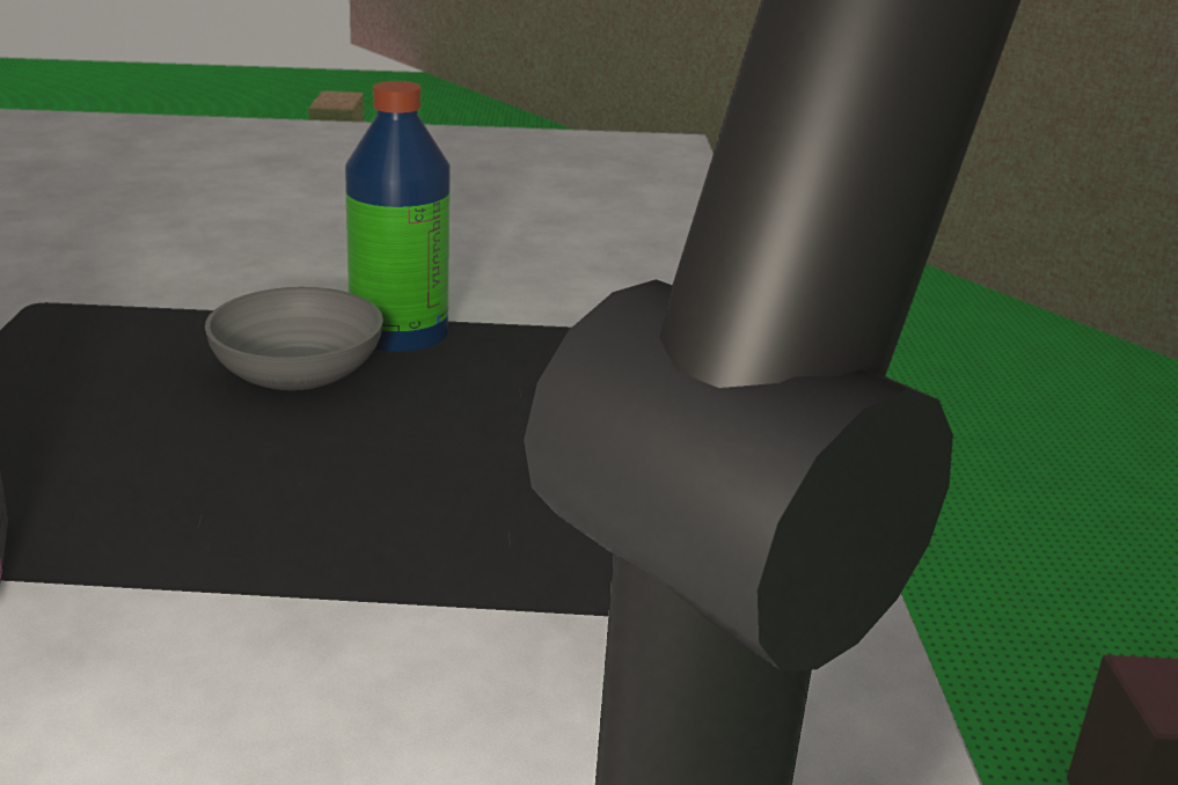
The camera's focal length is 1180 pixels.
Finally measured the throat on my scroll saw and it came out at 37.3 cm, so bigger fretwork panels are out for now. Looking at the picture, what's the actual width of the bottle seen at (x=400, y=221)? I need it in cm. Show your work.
Depth: about 76.7 cm
Edge pixels: (346, 216), (448, 216)
Size in the image = 448 - 346 = 102 px
Actual size = depth * size in the image / focal length = 76.7 * 102 / 1180 = 6.6 cm
